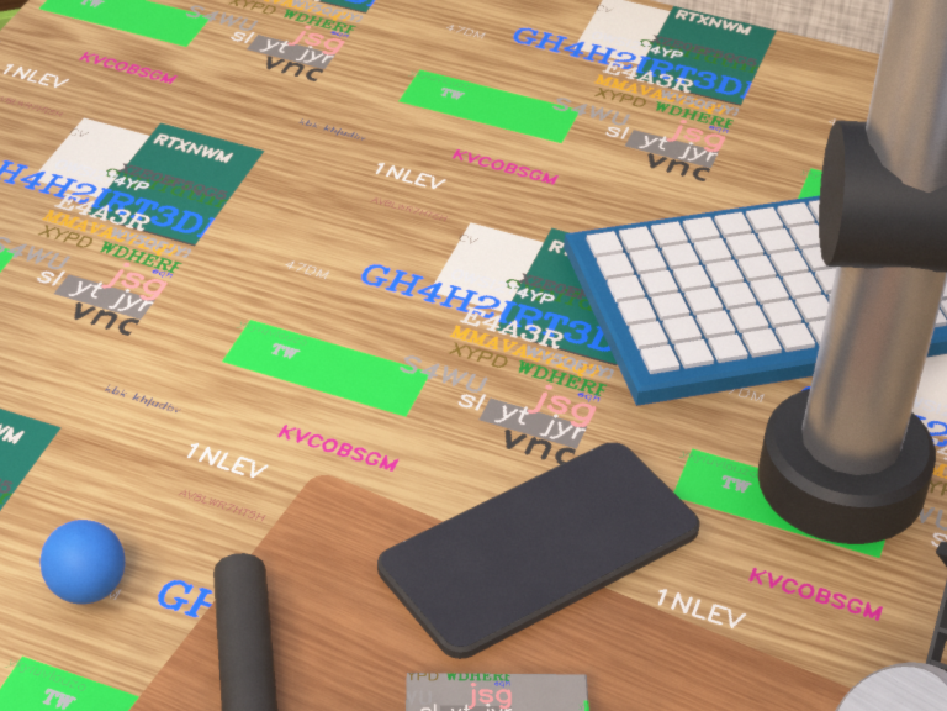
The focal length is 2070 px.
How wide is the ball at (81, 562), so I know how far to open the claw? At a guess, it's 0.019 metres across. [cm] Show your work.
Distance from the camera ≈ 96.4 cm
Edges: (40, 561), (125, 561)
Span in pixels = 125 - 40 = 85 px
True span = distance from the camera * span in pixels / focal length = 96.4 * 85 / 2070 = 4.0 cm
